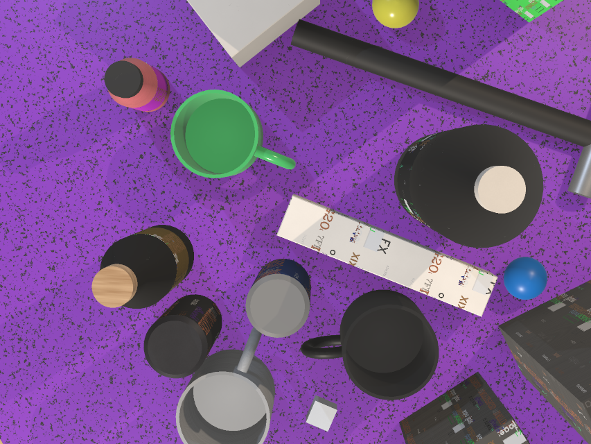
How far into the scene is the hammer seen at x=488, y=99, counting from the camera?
About 89.8 cm.

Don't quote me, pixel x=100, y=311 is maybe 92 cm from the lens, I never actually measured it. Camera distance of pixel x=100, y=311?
About 94.4 cm.

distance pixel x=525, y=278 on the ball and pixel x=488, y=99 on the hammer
About 16.7 cm.

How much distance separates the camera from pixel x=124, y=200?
About 93.7 cm.

